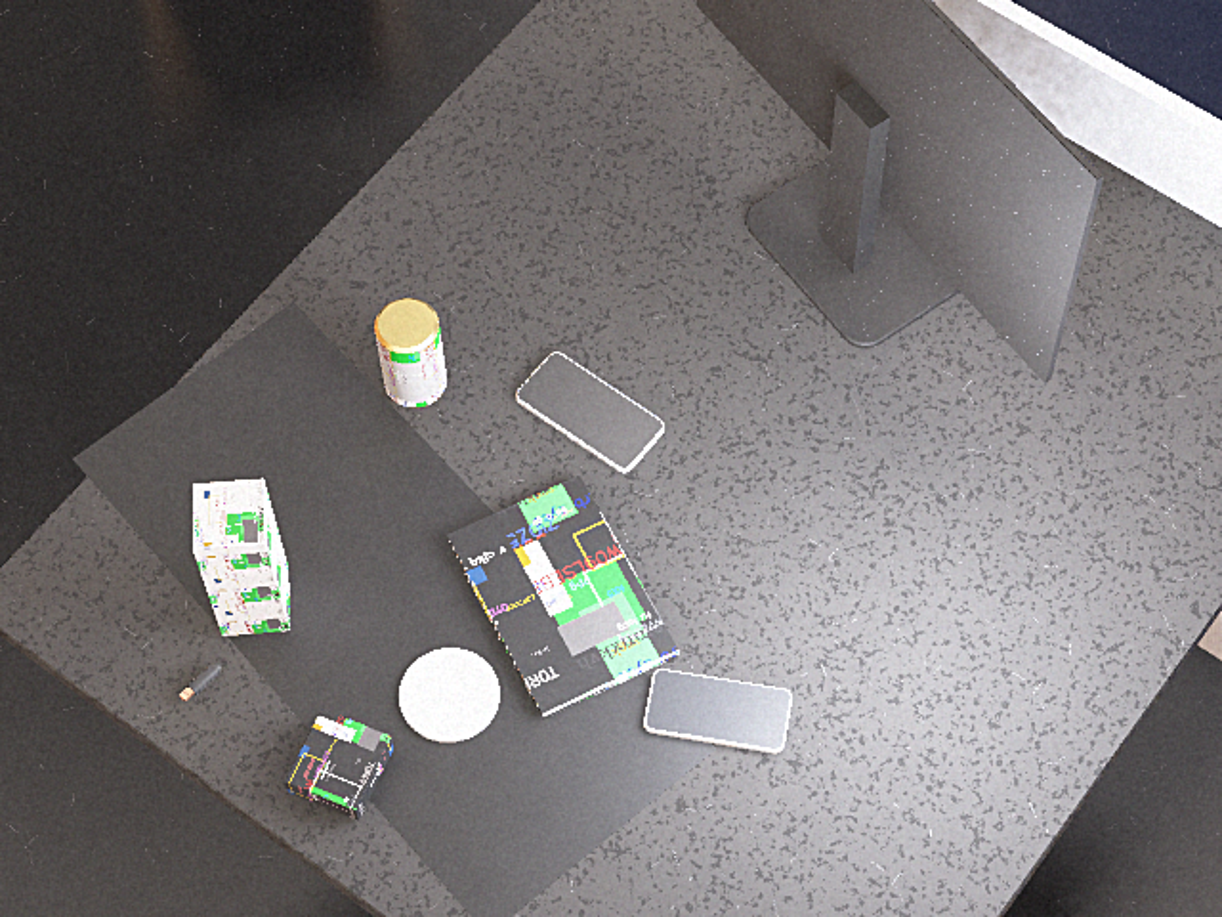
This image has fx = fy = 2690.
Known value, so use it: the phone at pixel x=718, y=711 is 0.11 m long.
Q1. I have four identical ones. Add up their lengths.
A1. It works out to 0.44 m.

